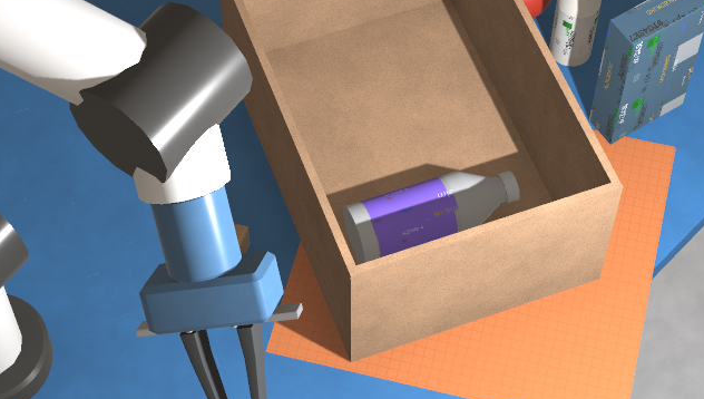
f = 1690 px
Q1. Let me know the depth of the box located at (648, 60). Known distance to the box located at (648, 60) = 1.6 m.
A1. 1.6 m.

